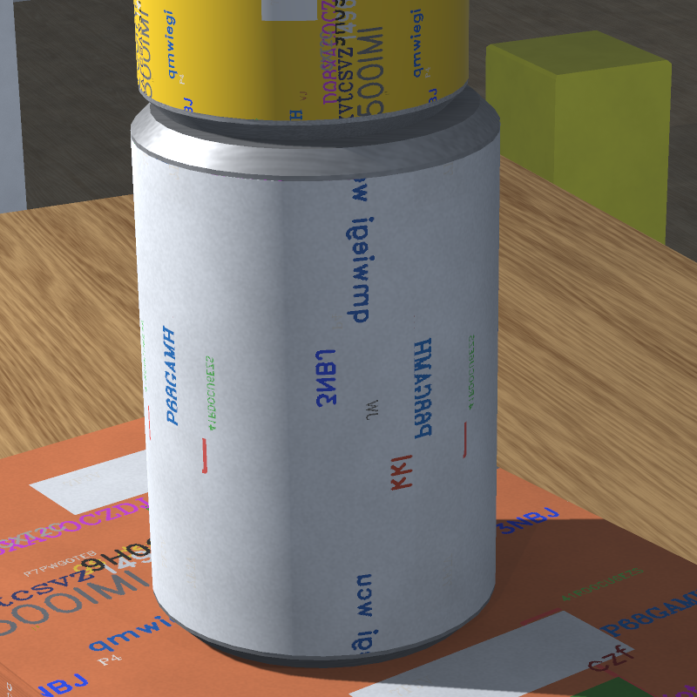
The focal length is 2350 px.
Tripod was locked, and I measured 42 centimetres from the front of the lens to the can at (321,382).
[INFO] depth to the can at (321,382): 42 centimetres
